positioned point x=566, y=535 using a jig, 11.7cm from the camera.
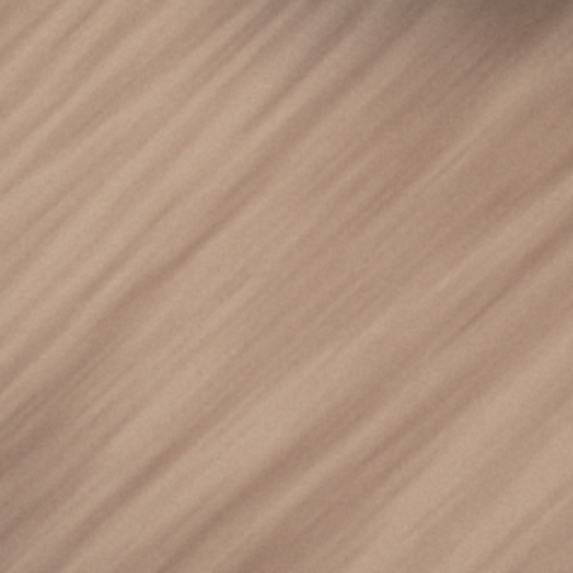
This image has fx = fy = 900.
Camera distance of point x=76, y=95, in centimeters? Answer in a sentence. The scene depth at point x=76, y=95 is 12.8cm.
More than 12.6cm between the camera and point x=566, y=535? no
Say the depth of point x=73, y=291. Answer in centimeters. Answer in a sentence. The distance between the lens and point x=73, y=291 is 12.6cm.
